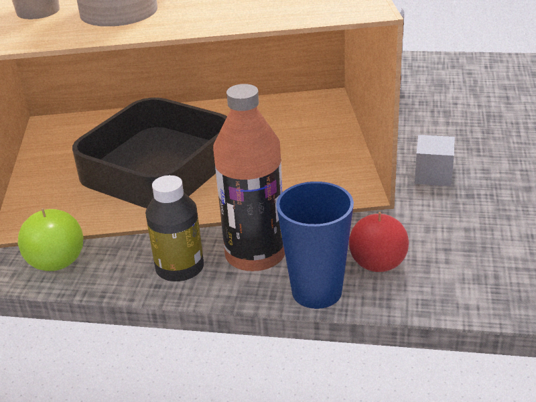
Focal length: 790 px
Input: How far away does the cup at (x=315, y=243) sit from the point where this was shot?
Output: Approximately 0.722 m.
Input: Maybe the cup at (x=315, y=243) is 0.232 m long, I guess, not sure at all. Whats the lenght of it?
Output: Approximately 0.124 m.
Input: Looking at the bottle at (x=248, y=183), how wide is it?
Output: Approximately 0.065 m.
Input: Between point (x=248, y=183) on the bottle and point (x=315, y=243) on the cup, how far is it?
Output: Approximately 0.096 m.
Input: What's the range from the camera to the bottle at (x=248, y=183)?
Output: Approximately 0.768 m.
